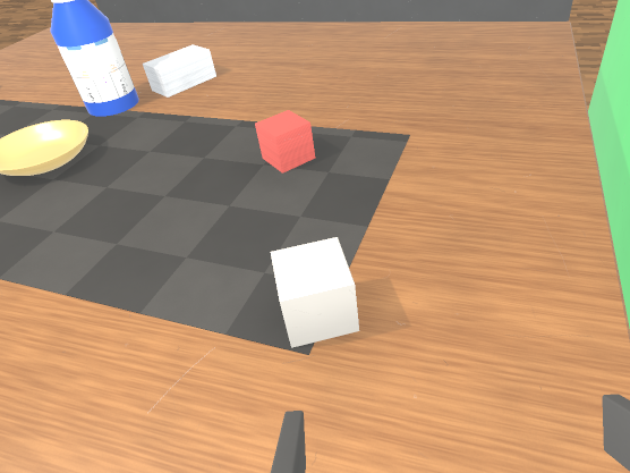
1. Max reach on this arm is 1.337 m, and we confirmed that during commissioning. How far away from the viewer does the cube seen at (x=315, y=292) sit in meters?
0.226
